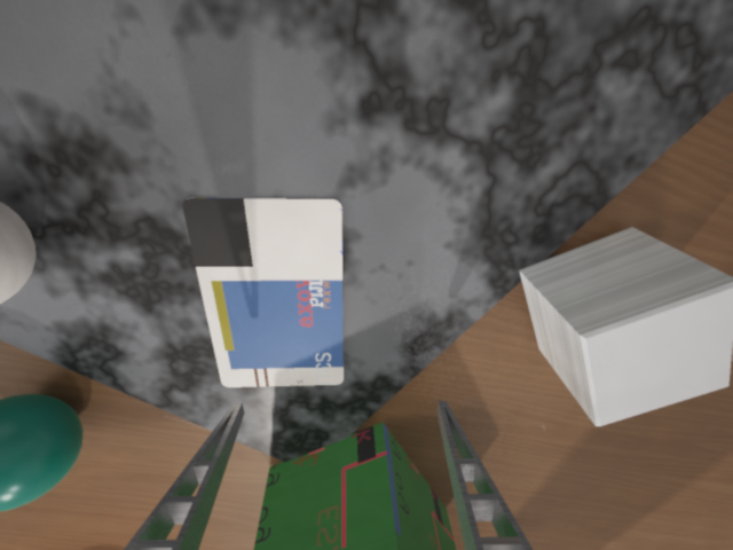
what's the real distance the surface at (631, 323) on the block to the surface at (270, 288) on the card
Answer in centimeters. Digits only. 11.8
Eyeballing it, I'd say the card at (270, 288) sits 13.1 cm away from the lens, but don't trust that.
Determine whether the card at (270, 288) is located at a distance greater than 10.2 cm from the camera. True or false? true
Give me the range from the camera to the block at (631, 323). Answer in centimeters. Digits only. 10.3
